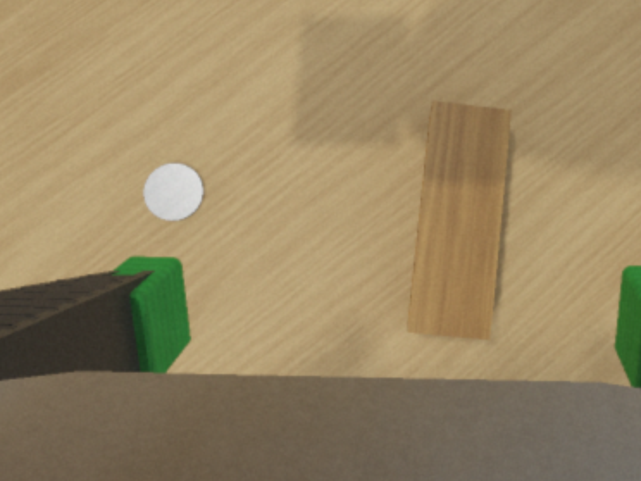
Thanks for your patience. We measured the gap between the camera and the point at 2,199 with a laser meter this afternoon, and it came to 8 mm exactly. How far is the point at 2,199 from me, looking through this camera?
Roughly 274 mm. The 8 mm figure must have the wrong number or unit.

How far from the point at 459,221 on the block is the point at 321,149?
68 mm

